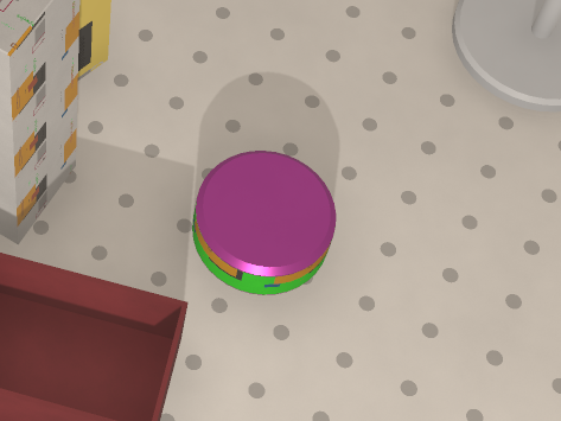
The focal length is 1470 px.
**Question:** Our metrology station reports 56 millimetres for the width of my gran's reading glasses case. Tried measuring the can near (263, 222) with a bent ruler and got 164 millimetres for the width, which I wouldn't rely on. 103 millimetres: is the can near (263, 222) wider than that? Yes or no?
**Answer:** No.

